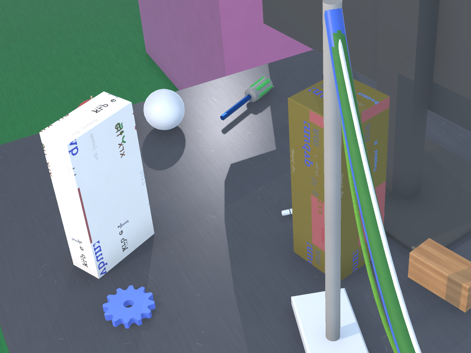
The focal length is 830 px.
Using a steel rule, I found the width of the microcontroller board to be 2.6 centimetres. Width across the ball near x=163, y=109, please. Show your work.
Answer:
Distance from the camera: about 112.6 cm
Edges: (149, 123), (178, 95)
Apparent span = sqrt((178 - 149)^2 + (123 - 95)^2) = 40 px
True span = distance from the camera * apparent span / focal length = 112.6 * 40 / 830 = 5.4 cm
